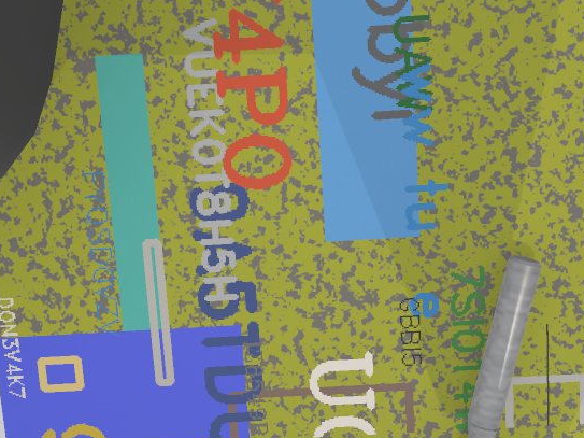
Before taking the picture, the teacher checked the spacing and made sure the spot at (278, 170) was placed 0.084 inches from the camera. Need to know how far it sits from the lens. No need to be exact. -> That 0.084 inches doesn't fit this picture. I'd estimate 6 inches.
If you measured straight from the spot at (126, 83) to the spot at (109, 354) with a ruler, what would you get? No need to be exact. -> Looks like 2 inches.
